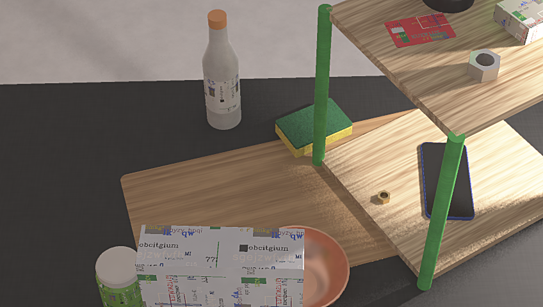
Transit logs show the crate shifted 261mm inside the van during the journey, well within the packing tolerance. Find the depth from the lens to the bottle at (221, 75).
1435mm

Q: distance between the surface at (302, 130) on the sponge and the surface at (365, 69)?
1234mm

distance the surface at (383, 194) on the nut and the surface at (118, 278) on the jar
468mm

